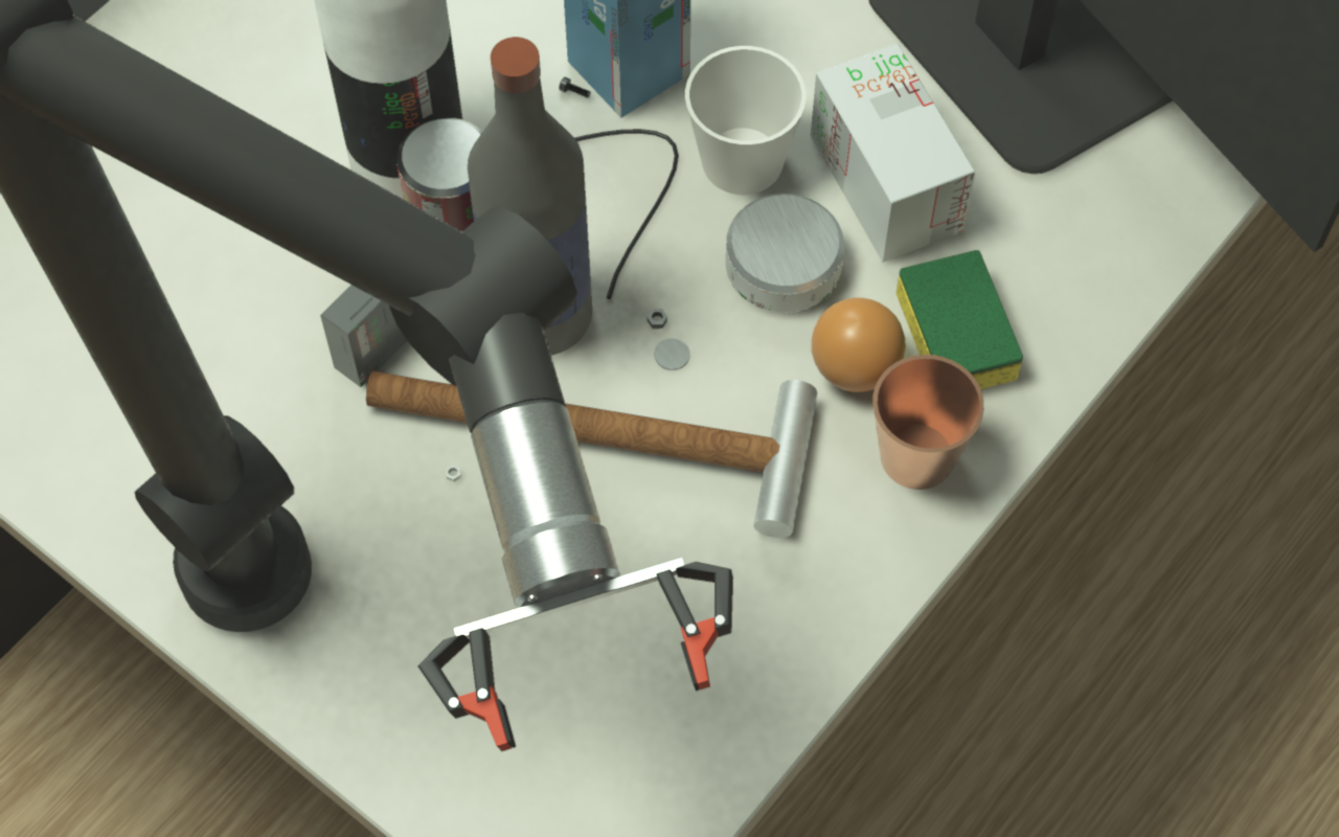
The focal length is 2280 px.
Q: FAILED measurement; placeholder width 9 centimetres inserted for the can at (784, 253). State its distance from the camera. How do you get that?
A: Actual span ≈ 8.4 cm
Opposite edges: (726, 253), (843, 253)
Span in pixels = 843 - 726 = 117 px
Distance = focal length × actual span / span in pixels = 2280 × 8.4 / 117 = 163.7 cm
